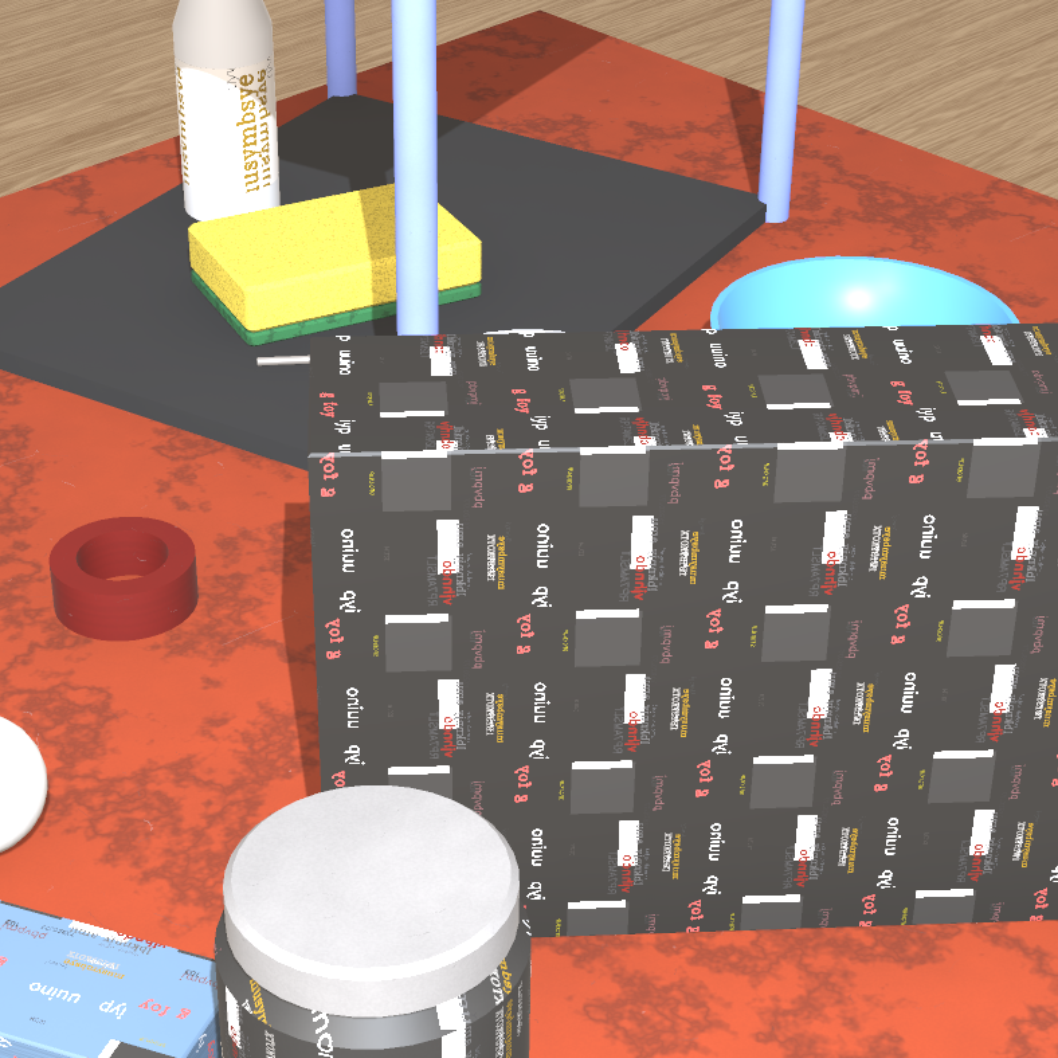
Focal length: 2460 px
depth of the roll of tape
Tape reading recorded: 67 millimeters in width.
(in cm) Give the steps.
True size = 6.7 cm, as given
Edge pixels: (51, 584), (197, 573)
Apparent size = √((197 - 51)² + (584 - 573)²) = 146 px
Distance = focal length × true size / apparent size = 2460 × 6.7 / 146 = 112.9 cm
